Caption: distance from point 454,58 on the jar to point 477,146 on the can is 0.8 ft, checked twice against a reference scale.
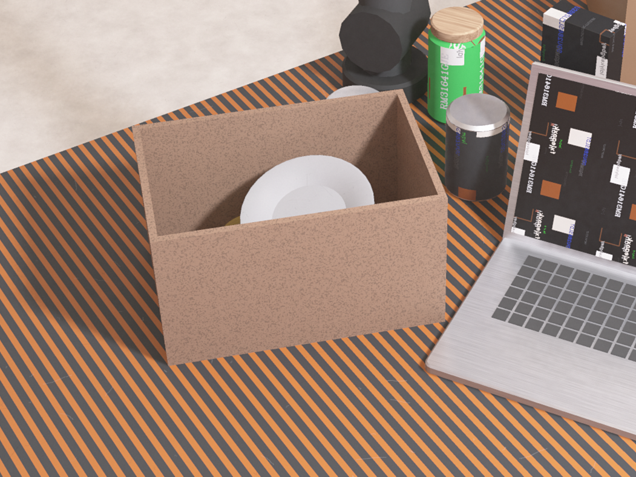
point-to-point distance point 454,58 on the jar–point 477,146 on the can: 0.8 ft
